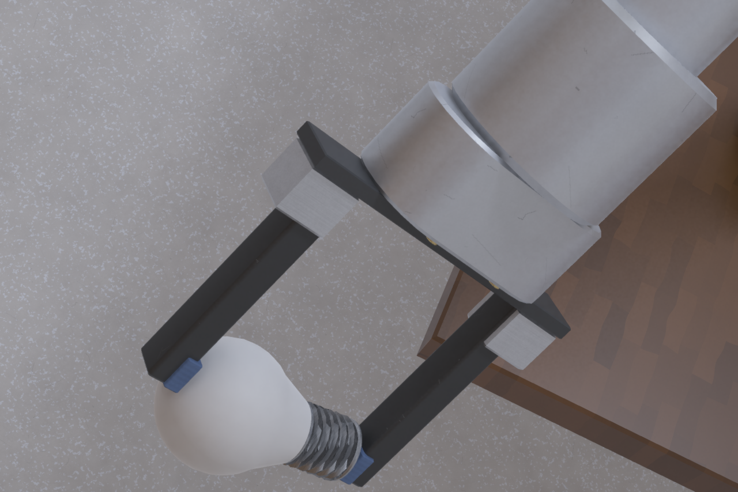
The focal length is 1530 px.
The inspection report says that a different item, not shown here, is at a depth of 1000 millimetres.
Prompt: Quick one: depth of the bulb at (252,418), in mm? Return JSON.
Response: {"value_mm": 531}

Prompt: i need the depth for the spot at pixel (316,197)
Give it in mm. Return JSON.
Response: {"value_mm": 500}

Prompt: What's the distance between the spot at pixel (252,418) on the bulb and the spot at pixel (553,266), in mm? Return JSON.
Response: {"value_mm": 118}

